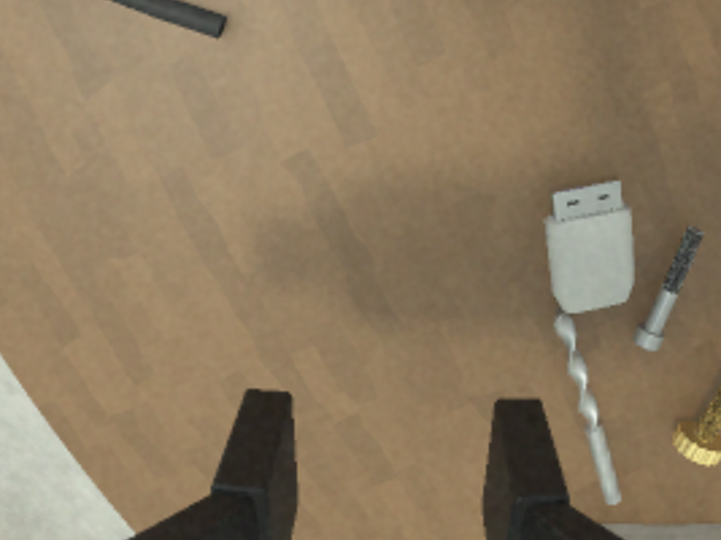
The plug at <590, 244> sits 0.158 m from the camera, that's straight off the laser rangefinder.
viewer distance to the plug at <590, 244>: 0.158 m
